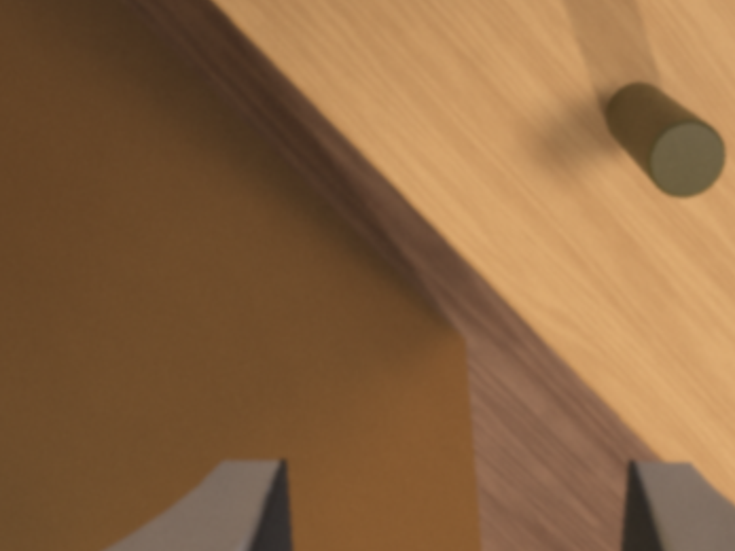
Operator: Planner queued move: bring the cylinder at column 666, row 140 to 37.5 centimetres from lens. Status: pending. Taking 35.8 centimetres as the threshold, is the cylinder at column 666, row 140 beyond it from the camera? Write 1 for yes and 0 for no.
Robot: 0
